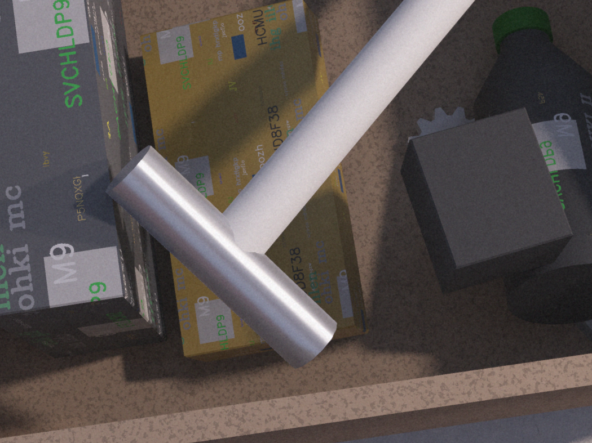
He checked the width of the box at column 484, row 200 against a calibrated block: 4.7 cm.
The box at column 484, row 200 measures 4.7 cm across.
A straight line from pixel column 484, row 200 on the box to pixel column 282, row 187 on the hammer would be 6.8 cm long.
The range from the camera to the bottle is 51.8 cm.
